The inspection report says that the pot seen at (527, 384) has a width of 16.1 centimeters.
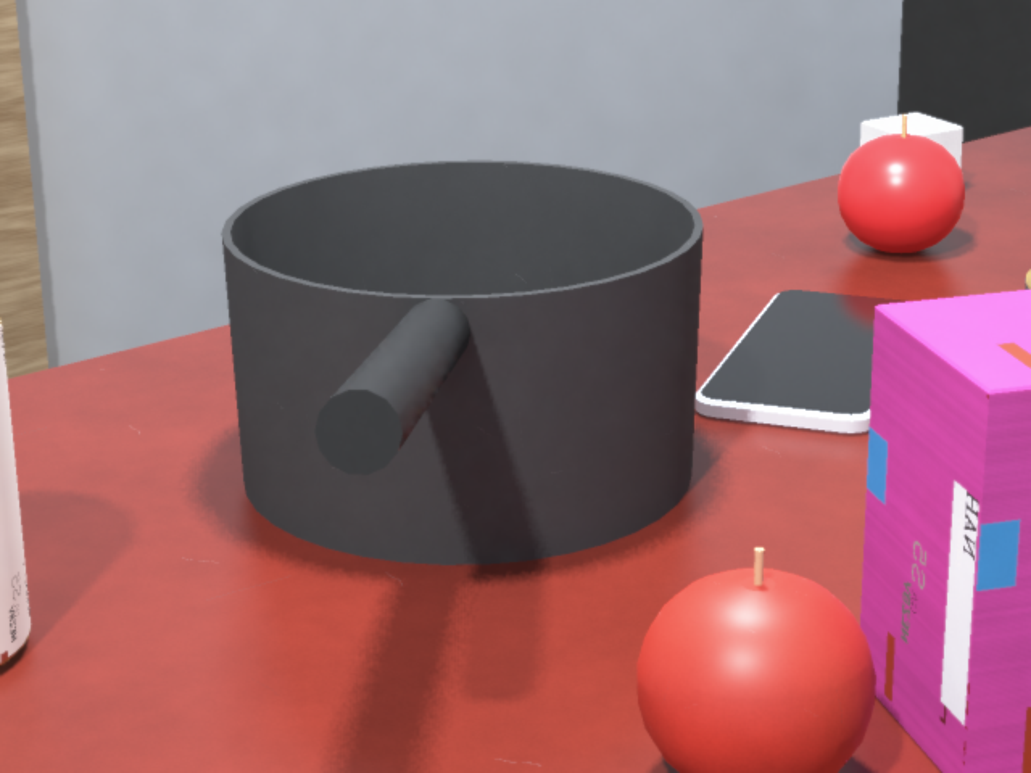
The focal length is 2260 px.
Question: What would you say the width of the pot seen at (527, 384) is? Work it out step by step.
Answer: True span ≈ 16.1 cm (given)
So the width is 16.1 cm.
